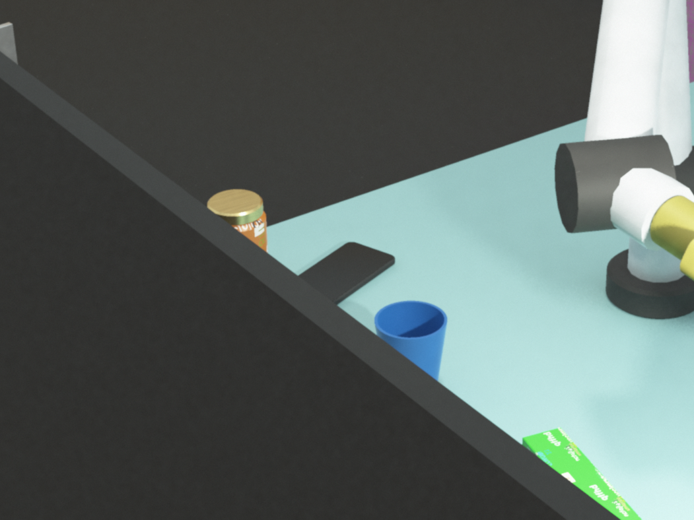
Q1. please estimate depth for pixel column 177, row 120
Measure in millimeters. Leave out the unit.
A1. 4197

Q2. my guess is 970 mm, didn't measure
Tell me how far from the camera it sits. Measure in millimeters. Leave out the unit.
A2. 4197

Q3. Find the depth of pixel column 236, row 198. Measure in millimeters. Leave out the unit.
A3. 1883

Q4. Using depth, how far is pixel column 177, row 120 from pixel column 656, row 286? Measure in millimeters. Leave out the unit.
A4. 2459

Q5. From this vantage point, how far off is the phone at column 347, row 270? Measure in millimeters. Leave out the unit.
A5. 1978

